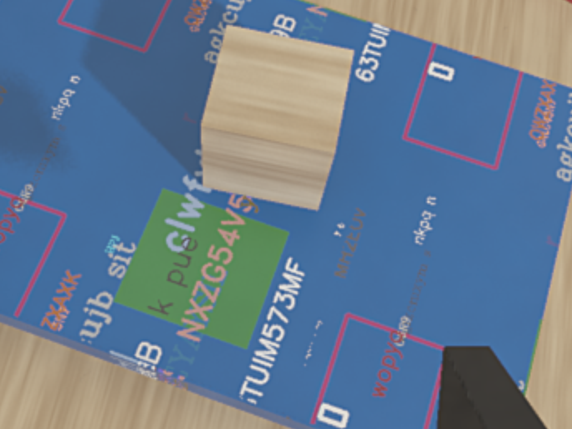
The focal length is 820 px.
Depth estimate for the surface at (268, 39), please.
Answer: About 27.3 centimeters.
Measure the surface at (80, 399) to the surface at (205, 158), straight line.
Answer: About 9.6 centimeters.
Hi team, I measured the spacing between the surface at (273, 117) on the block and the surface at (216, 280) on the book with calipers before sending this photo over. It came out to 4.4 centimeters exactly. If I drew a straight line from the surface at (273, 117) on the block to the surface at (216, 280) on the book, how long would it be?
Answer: 4.4 centimeters.
